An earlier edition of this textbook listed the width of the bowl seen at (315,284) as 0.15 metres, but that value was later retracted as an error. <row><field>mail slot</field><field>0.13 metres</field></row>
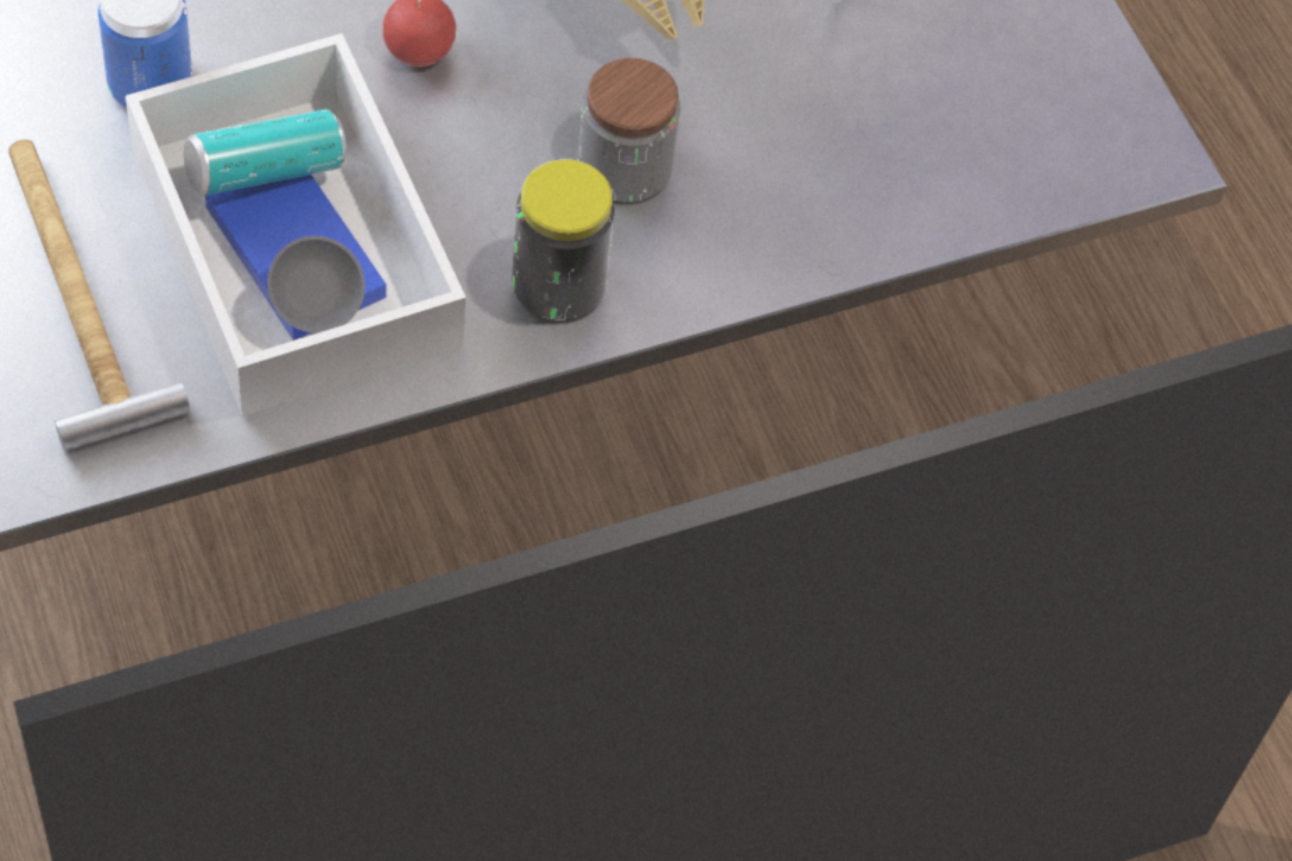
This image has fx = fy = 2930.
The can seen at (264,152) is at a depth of 2.51 metres.
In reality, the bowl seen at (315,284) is 0.08 metres wide.
